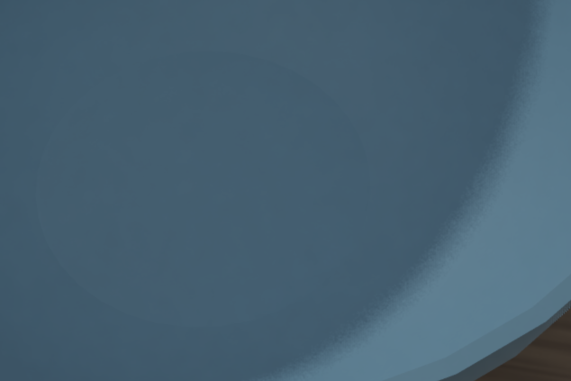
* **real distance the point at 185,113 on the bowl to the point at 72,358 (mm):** 71
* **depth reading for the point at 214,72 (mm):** 311
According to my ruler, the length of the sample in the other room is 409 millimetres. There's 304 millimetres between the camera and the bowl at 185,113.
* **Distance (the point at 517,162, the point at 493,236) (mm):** 18
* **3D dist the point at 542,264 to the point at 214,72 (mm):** 105
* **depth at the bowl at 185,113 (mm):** 304
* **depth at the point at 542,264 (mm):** 241
